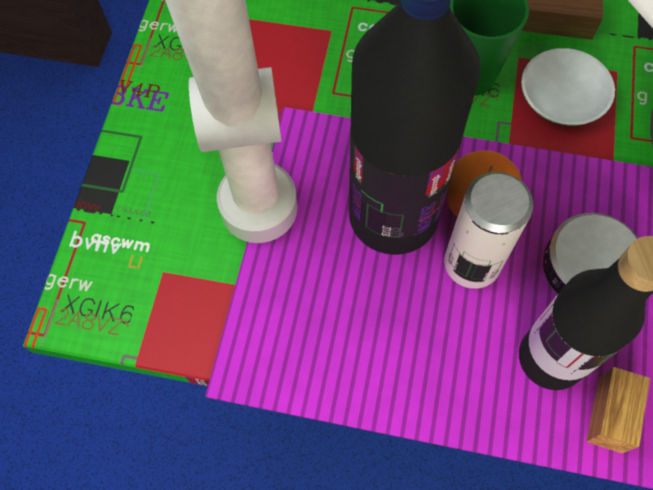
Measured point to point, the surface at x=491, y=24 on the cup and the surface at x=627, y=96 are 16.4cm apart.
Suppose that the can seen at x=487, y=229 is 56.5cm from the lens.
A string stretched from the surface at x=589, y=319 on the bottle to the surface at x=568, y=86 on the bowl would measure 34.8cm.
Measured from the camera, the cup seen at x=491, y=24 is 74.5cm away.
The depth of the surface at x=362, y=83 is 49.2cm.
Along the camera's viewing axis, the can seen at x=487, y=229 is 56.5cm out.
